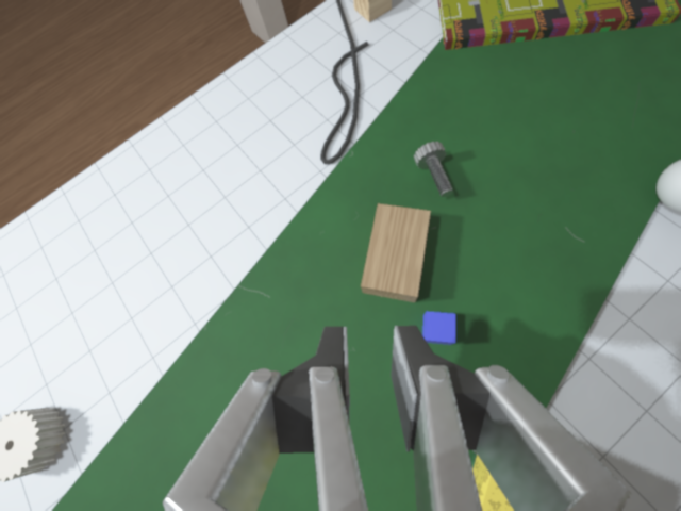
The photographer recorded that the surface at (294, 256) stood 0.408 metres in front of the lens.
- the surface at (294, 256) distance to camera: 0.408 metres.
